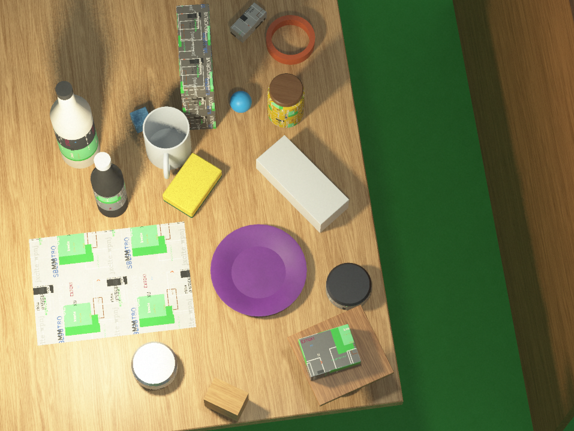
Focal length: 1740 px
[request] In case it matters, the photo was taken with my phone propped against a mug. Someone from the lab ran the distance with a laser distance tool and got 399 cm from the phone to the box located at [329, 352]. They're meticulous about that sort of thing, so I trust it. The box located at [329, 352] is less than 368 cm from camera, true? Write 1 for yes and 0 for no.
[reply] 0
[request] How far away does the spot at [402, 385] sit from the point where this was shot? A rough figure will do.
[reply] 504 cm
